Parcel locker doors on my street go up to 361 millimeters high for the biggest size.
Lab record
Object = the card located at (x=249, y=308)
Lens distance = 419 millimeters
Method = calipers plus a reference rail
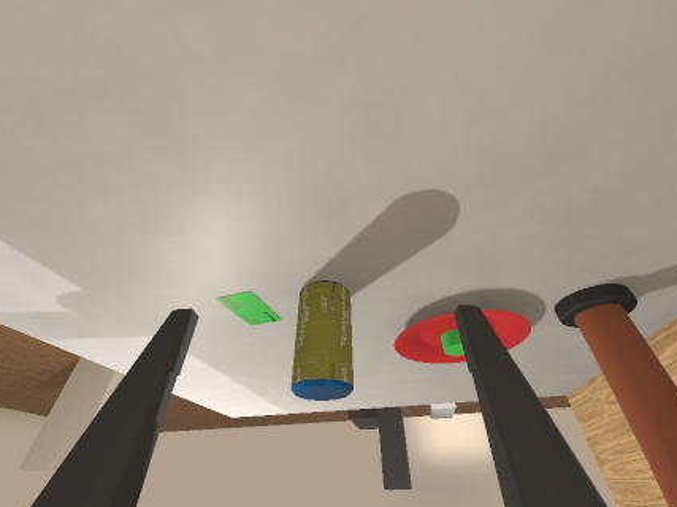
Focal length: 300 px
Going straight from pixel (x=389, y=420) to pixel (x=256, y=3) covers 2014 millimeters.
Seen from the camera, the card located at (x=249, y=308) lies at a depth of 419 millimeters.
